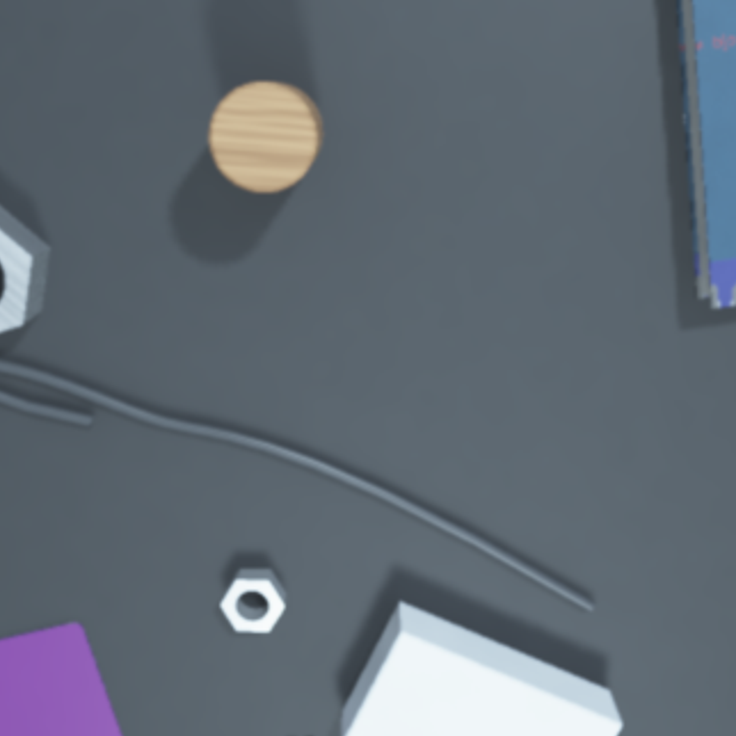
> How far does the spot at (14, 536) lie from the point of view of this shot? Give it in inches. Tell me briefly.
It's about 15 inches away.
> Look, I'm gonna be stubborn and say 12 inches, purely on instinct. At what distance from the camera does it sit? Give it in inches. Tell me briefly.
I'd say 15 inches.
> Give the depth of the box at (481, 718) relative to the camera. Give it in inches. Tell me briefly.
Roughly 14.7 inches.
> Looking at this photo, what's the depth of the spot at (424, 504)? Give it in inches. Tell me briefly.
14.8 inches or so.
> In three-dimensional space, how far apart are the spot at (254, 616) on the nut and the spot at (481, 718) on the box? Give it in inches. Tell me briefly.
Close to 3.5 inches.
